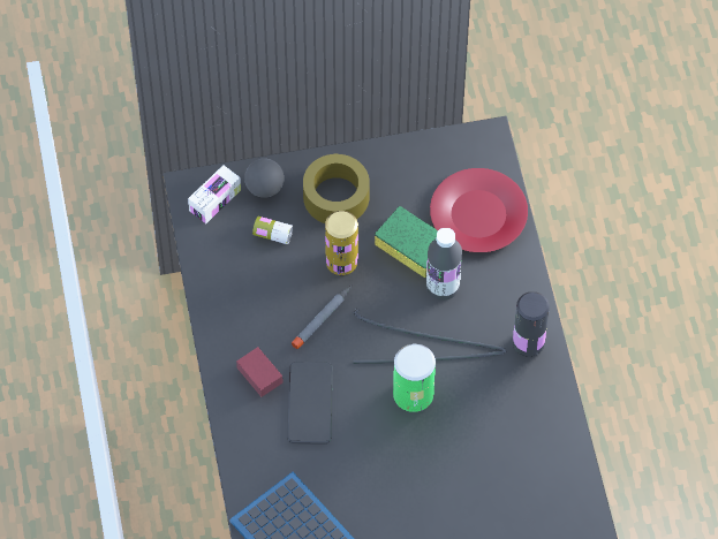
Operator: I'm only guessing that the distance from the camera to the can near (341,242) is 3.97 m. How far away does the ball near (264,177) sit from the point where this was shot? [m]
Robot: 4.62 m
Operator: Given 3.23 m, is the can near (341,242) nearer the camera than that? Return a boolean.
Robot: false
